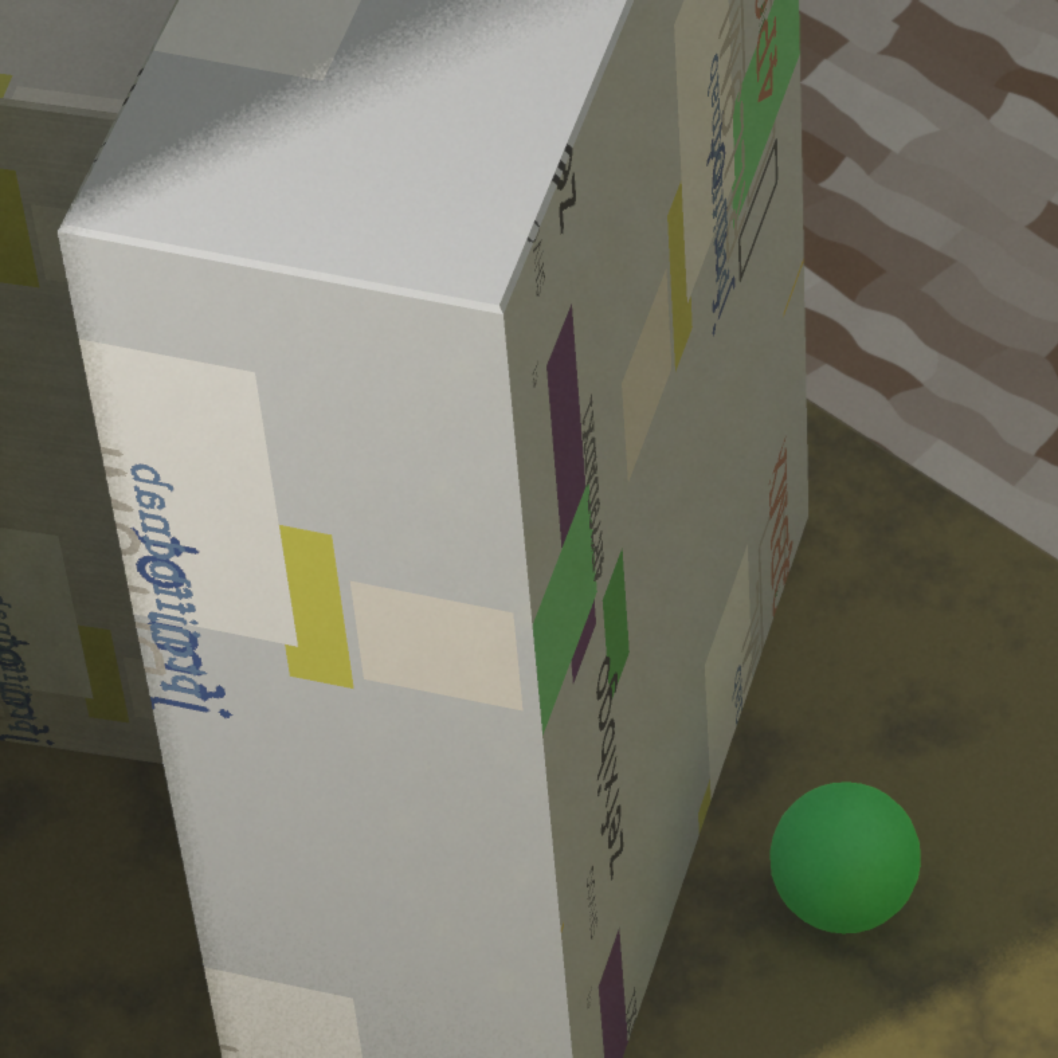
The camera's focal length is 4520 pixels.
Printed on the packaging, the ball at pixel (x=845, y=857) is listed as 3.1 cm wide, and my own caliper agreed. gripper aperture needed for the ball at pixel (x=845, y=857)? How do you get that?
Real size = 3.1 cm (from the question)
No estimate is needed, so the answer is 3.1 cm.
